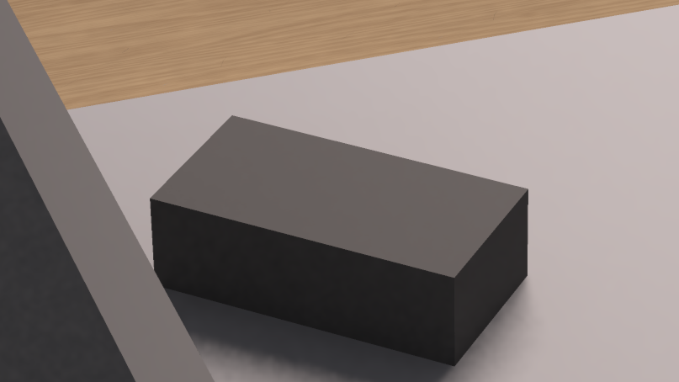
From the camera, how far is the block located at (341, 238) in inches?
29.4
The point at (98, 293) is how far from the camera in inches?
18.5
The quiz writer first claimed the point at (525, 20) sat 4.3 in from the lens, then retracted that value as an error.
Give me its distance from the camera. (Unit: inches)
107.6
